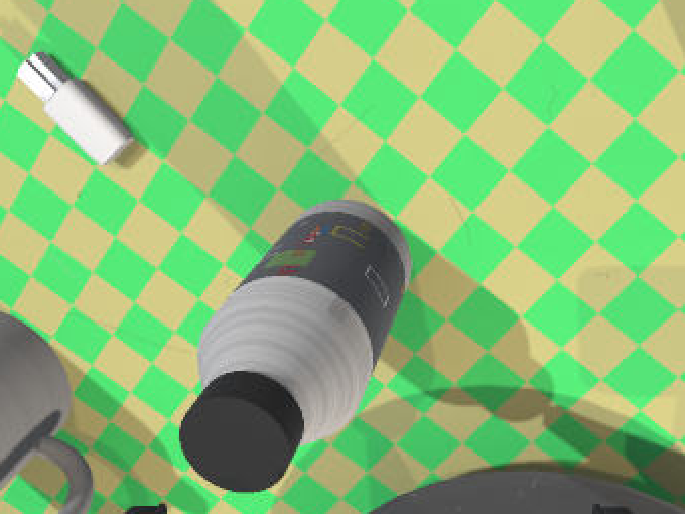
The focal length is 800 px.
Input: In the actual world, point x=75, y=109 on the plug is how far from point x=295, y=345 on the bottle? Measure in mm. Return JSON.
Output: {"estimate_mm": 147}
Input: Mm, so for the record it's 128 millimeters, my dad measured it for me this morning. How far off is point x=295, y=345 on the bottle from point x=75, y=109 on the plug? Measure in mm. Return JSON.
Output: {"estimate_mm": 128}
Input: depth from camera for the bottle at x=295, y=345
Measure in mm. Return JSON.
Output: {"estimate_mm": 195}
